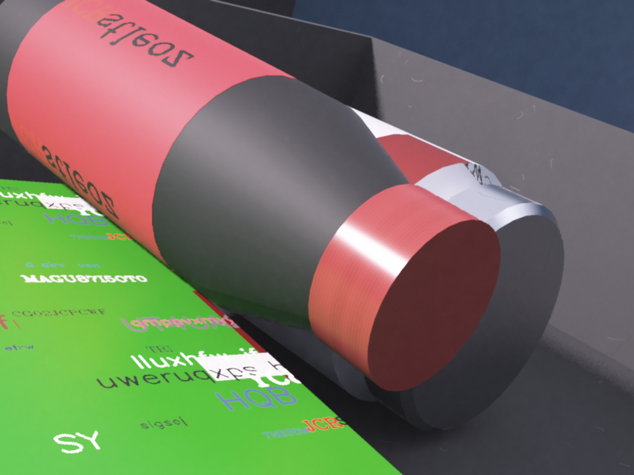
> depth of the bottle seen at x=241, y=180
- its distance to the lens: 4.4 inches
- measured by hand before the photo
4.4 inches
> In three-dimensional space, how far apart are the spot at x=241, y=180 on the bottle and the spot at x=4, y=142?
5 inches
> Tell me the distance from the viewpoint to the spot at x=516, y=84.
120.8 inches
